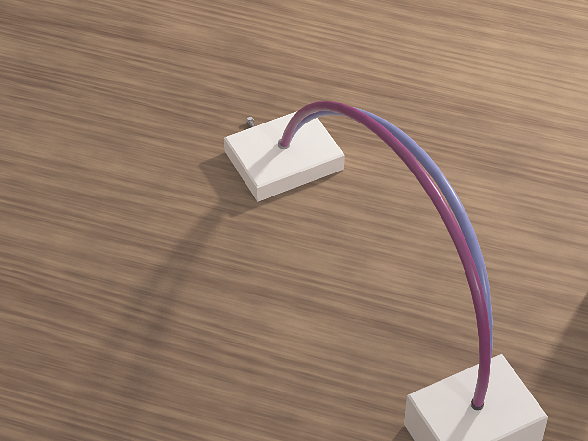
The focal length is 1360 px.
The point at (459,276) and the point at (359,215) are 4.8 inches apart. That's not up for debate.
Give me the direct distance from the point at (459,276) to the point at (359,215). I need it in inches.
4.8 inches
